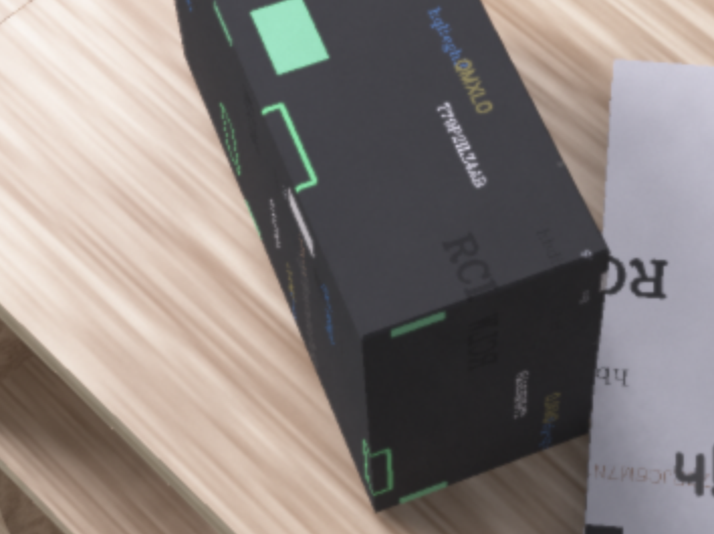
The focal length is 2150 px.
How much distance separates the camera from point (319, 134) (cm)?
50.2 centimetres.
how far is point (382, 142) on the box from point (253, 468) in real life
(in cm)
11 centimetres.
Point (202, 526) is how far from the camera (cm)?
75.2 centimetres.
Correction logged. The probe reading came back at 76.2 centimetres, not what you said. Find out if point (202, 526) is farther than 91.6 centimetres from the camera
No.
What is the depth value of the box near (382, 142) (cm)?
50.7 centimetres.
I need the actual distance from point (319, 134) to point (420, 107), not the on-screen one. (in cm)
2.5 centimetres.
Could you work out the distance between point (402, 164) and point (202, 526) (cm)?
29 centimetres.
